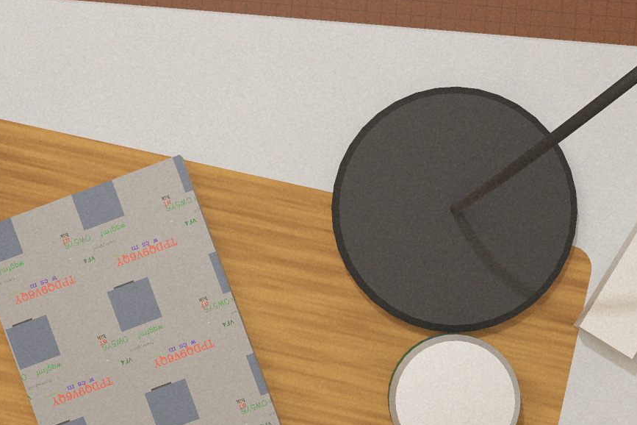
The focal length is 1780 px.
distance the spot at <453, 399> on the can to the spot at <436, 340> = 0.04 m.
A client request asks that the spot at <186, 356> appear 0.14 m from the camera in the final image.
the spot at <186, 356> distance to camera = 1.16 m.
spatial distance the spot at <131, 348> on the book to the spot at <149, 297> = 0.04 m.
